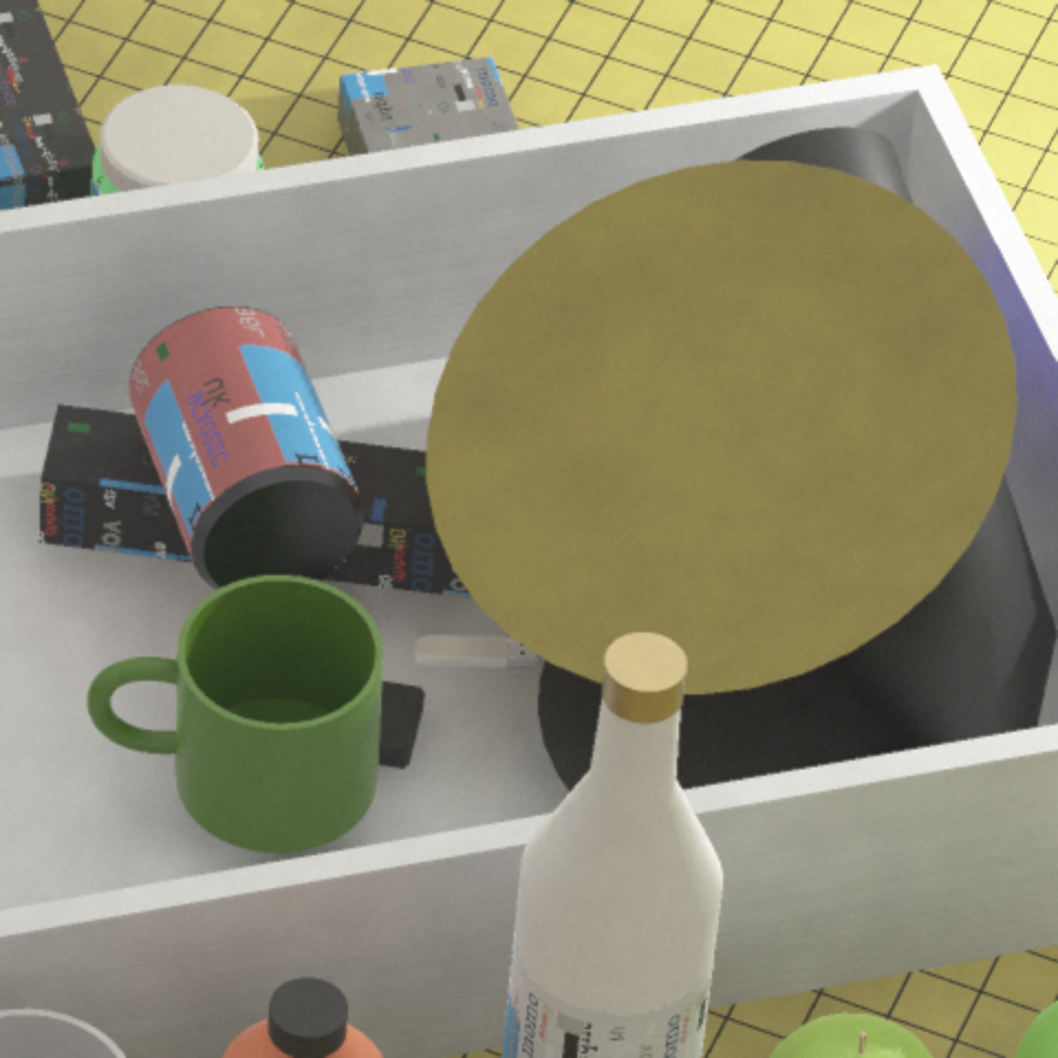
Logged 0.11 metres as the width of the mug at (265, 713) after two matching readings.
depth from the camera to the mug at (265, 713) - 3.02 metres
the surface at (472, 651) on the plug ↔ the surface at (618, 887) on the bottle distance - 0.38 metres
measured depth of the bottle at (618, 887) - 2.69 metres
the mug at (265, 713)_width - 0.11 metres
